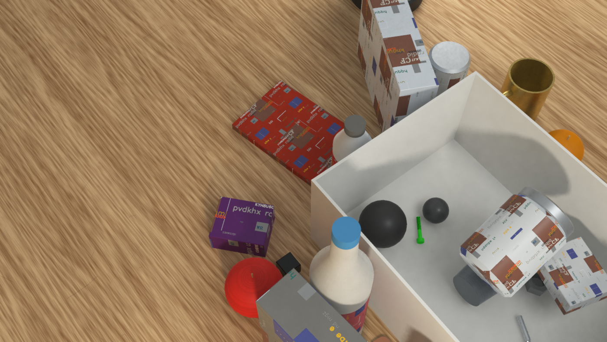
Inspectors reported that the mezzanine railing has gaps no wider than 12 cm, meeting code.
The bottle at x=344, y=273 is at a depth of 73 cm.
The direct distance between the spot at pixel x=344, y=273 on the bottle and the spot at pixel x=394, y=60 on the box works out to 37 cm.
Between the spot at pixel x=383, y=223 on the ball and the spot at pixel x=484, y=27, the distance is 50 cm.
